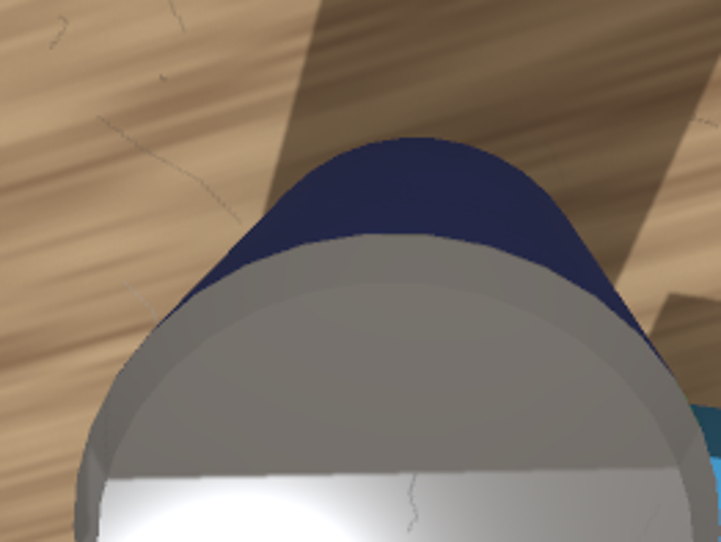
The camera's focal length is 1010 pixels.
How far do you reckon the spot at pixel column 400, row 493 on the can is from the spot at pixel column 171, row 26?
12.9 centimetres
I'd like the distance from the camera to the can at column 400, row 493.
10.7 centimetres
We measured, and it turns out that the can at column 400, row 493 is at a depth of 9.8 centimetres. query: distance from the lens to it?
9.8 centimetres
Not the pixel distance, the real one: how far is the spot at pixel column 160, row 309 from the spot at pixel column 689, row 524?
12.9 centimetres
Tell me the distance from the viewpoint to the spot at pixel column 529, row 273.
9.5 centimetres
